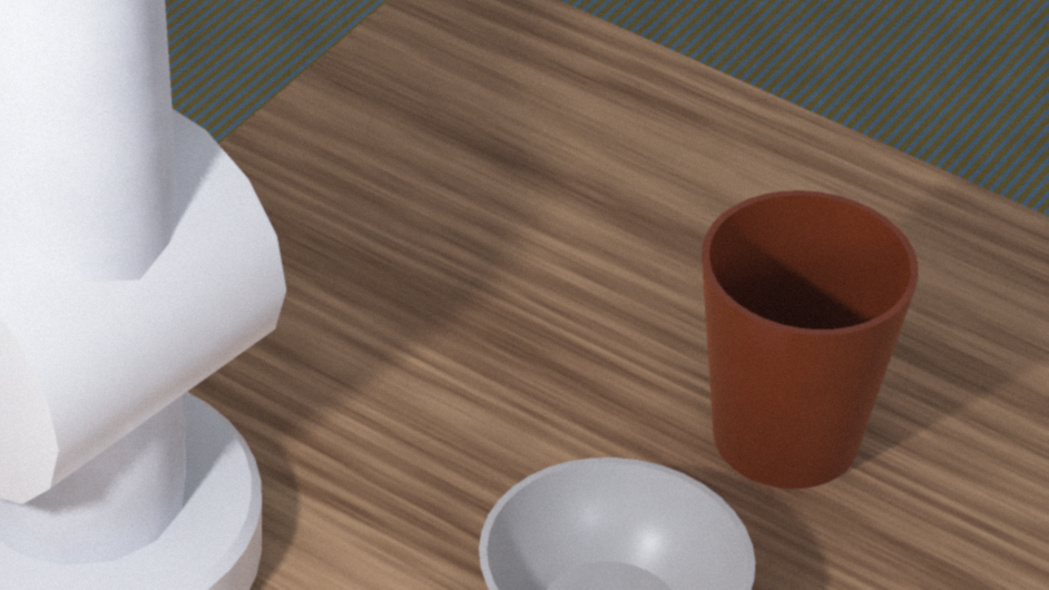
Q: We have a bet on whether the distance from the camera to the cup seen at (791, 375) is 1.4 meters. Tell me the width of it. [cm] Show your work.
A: Distance from the camera ~ 142.3 cm
Edges: (705, 306), (885, 369)
Size in pixels = sqrt((885 - 705)**2 + (369 - 306)**2) = 191 px
Focal length ~ 3650 px
Real size = distance from the camera * size in pixels / focal length = 142.3 * 191 / 3650 = 7.4 cm
